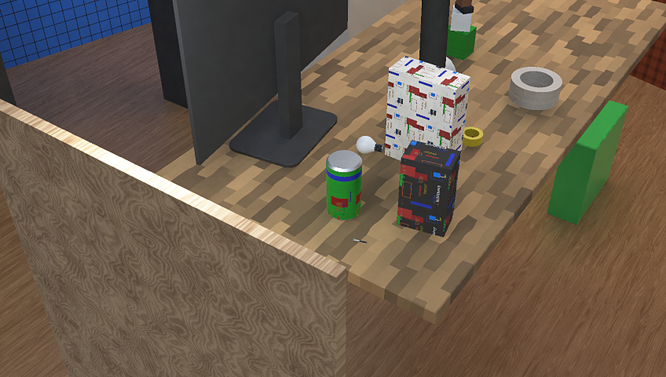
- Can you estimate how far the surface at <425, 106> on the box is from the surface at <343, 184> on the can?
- 0.24 meters.
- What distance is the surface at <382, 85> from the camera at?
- 1.81 meters.
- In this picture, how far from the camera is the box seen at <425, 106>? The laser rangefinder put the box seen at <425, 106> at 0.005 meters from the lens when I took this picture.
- 0.005 meters can't be right. It looks like about 1.45 meters.
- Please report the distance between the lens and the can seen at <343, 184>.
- 1.36 meters.
